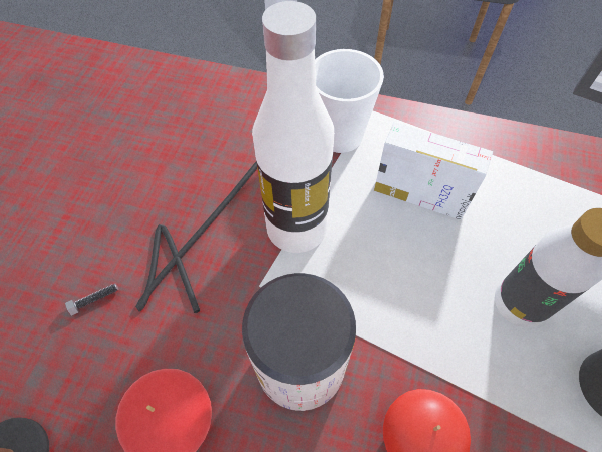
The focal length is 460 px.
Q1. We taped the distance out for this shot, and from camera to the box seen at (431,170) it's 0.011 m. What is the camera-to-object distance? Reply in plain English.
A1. I think there's been a mix-up: it looks like 0.416 m, not 0.011 m.

